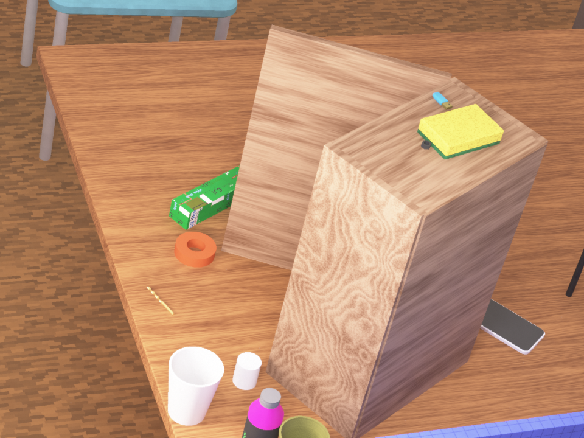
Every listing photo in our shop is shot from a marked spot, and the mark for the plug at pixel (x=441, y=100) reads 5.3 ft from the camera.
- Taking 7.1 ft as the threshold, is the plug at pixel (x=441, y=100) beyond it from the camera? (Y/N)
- N
